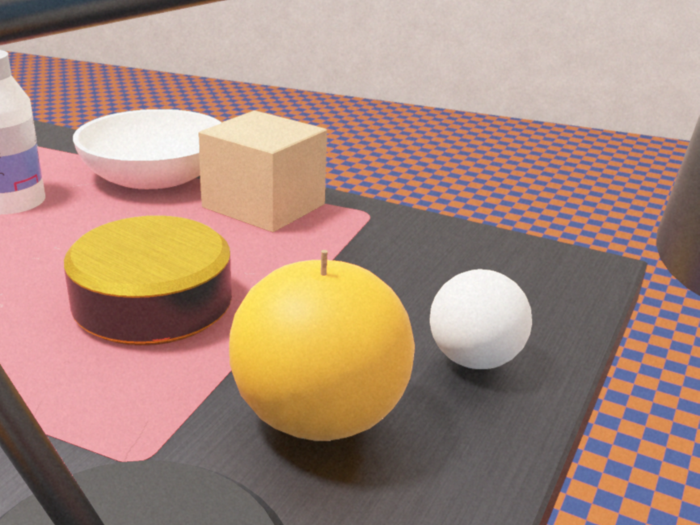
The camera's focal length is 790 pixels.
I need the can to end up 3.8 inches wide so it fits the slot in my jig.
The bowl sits 23.9 inches from the camera.
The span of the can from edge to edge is 3.2 inches.
